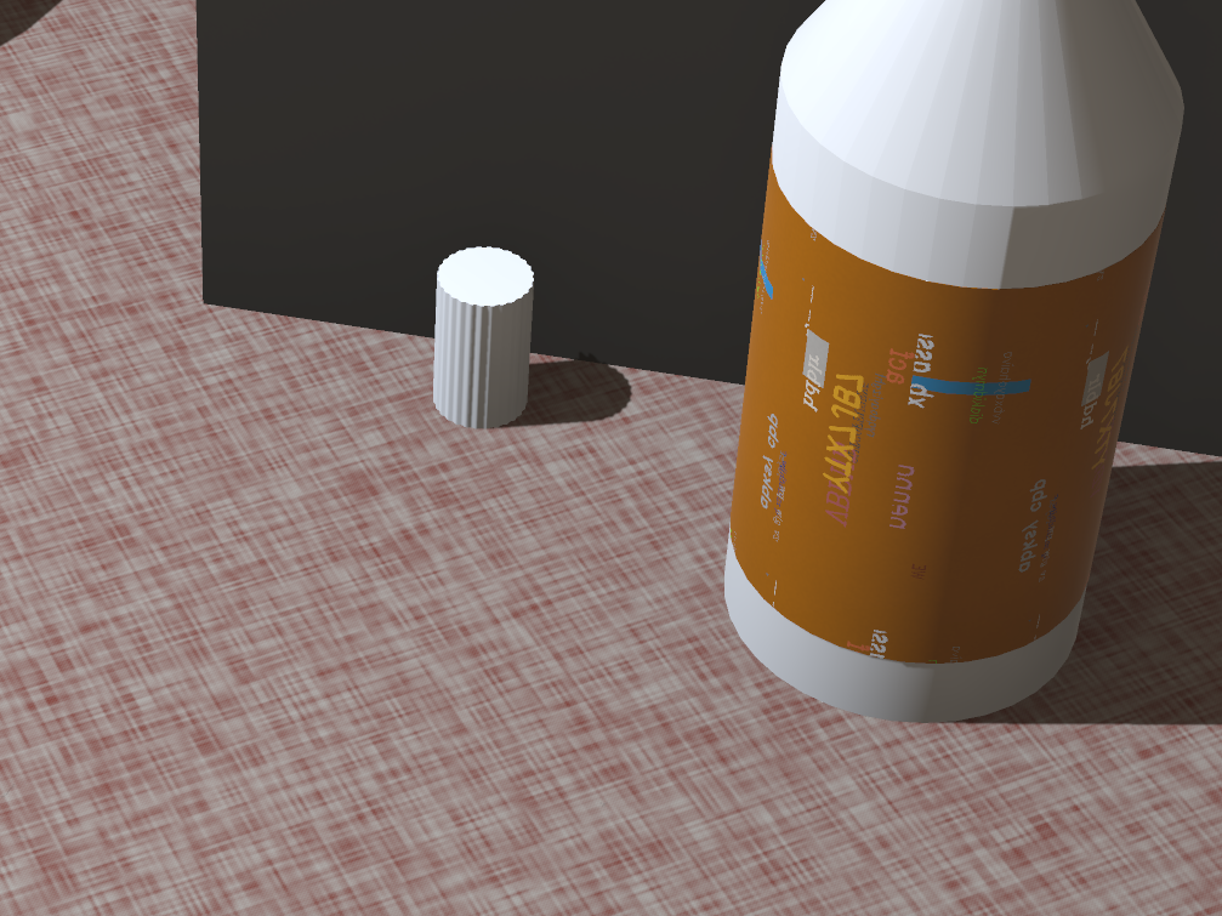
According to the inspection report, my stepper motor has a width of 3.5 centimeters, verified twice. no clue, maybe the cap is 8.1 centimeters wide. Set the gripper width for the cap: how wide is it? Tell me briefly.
The cap: about 1.9 centimeters.
